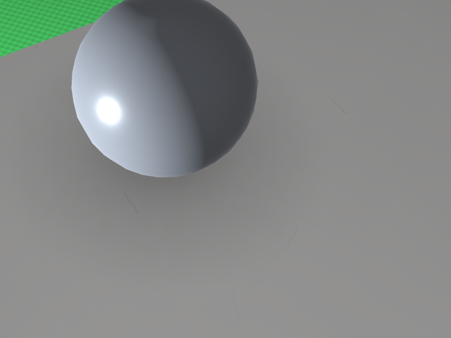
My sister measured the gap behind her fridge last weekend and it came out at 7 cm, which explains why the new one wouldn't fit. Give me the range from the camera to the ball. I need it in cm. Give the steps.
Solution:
Physical size: about 6.3 cm
Edges: (88, 33), (241, 135)
Size in pixels = sqrt((241 - 88)^2 + (135 - 33)^2) = 184 px
Focal length: about 670 px
Distance from the camera = focal length * physical size / size in pixels = 670 * 6.3 / 184 = 22.9 cm
